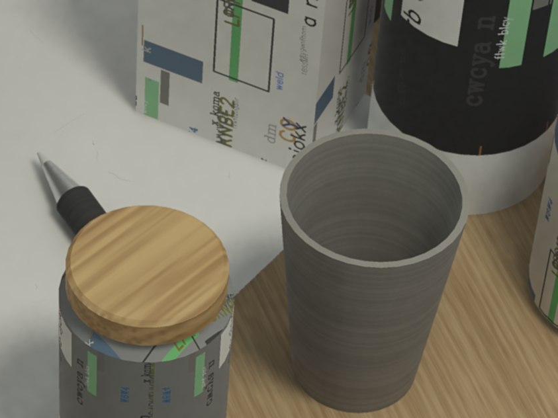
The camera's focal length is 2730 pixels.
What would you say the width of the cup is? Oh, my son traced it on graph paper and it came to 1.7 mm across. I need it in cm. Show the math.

1.7 mm can't be right, so I'll go by the picture.
Depth ≈ 113.9 cm
Endpoints: (282, 243), (441, 295)
Size in the image = √((441 − 282)² + (295 − 243)²) = 167 px
Physical size = depth × size in the image / focal length = 113.9 × 167 / 2730 = 7.0 cm
